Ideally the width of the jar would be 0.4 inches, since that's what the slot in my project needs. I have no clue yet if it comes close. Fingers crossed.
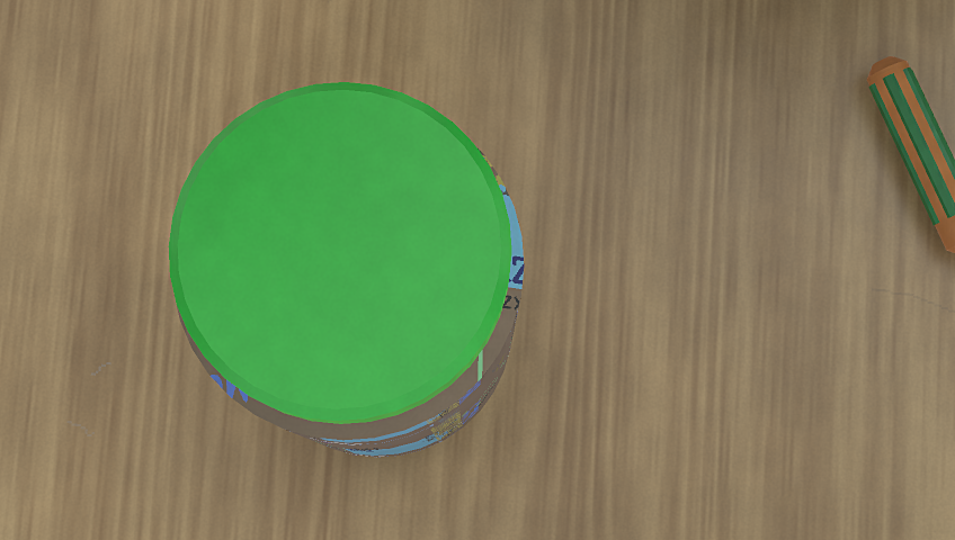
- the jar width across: 2.7 inches.
